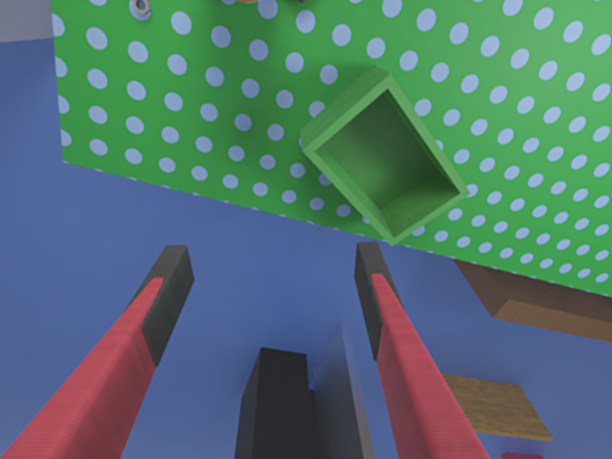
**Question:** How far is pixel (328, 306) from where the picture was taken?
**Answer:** 155.6 cm

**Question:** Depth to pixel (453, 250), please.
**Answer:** 47.2 cm

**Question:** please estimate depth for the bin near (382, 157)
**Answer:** 38.5 cm

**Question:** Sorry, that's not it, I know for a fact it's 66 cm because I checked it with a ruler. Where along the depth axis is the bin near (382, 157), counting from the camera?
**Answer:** 66 cm

